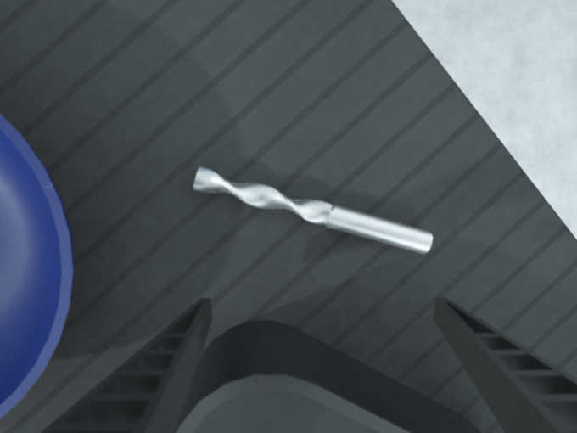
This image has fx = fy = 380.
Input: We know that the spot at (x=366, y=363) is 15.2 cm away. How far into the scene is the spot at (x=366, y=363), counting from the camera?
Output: 15.2 cm
